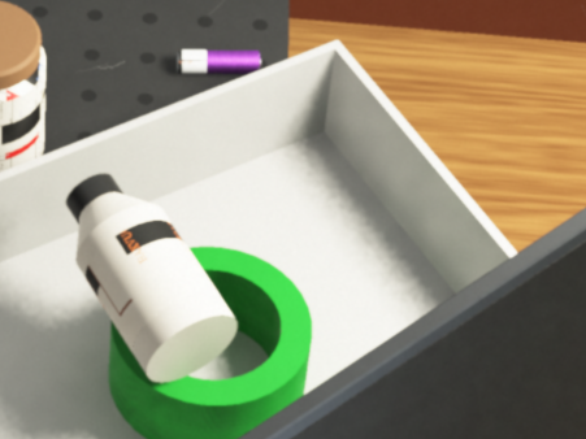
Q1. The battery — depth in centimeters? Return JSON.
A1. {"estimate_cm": 167}

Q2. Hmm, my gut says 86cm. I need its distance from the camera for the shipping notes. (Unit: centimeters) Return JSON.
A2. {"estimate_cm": 167}

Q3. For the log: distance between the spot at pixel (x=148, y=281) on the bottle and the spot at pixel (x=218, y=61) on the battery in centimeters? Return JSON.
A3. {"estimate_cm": 27}

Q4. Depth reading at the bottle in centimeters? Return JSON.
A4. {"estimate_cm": 143}

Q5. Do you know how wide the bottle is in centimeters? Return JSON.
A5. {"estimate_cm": 5}

